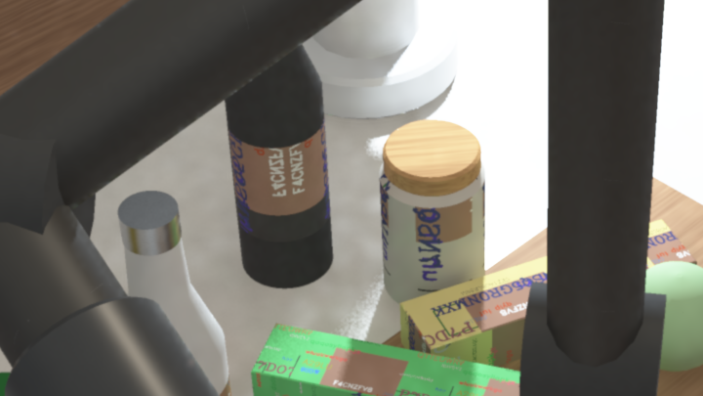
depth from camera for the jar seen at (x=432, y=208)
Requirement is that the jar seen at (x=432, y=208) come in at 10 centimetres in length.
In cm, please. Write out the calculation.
Actual size ~ 10.6 cm
Edge pixels: (430, 119), (437, 290)
Size in pixels = sqrt((437 - 430)**2 + (290 - 119)**2) = 171 px
Focal length ~ 2020 px
Distance = focal length * actual size / size in pixels = 2020 * 10.6 / 171 = 125.2 cm
